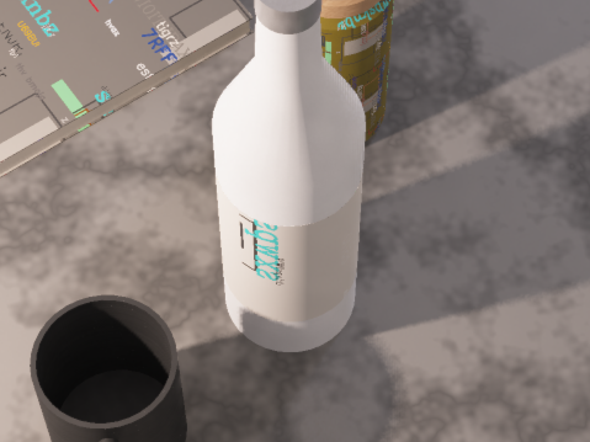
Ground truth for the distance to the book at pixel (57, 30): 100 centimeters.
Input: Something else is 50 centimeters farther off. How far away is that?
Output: 150 centimeters
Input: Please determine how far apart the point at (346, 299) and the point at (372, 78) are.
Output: ~11.5 centimeters
